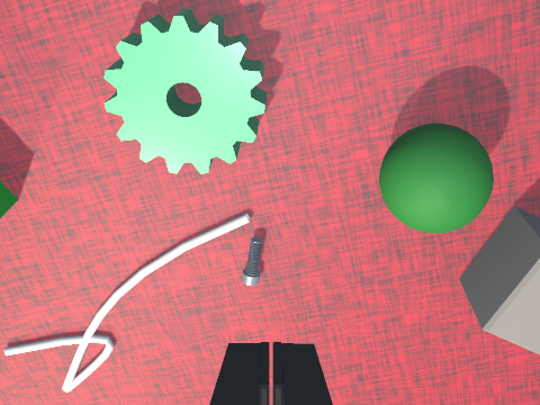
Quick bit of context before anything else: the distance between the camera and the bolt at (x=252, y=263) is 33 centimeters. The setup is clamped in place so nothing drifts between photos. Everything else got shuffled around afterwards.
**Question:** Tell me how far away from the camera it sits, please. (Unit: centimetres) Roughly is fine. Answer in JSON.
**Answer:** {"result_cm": 33}

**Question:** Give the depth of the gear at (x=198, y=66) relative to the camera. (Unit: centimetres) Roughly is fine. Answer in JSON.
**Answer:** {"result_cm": 27}

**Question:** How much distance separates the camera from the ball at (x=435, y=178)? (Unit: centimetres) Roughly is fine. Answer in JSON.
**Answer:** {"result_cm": 26}

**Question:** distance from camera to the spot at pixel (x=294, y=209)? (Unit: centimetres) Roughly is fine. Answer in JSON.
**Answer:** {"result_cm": 32}

